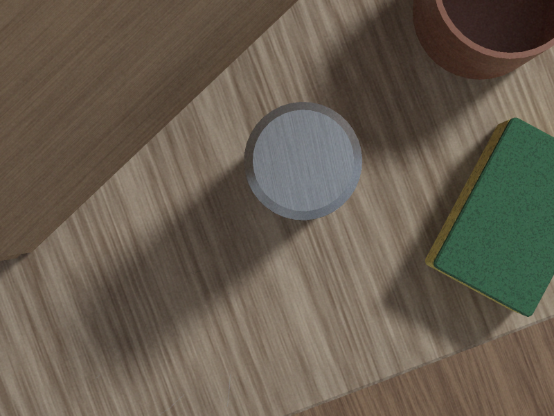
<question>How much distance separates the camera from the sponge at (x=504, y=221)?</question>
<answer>roughly 56.5 centimeters</answer>
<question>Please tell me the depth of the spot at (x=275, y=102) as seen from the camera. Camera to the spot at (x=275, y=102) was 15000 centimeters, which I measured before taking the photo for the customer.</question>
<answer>I think there's been a mix-up: it looks like 60.4 centimeters, not 15000 centimeters.</answer>
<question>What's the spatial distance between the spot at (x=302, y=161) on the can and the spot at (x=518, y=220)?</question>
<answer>roughly 15.3 centimeters</answer>
